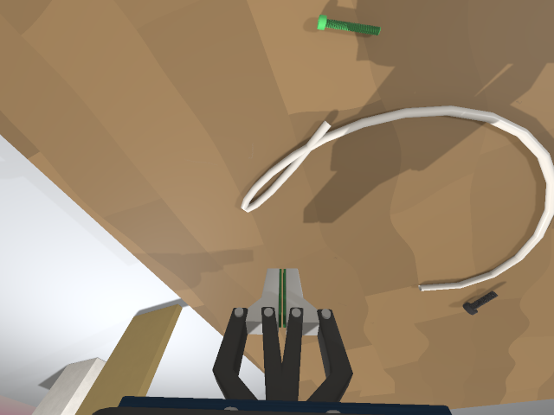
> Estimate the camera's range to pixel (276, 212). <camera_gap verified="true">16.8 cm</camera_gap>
The depth is 16.8 cm.
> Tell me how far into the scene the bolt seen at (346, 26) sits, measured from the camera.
That's 10.4 cm.
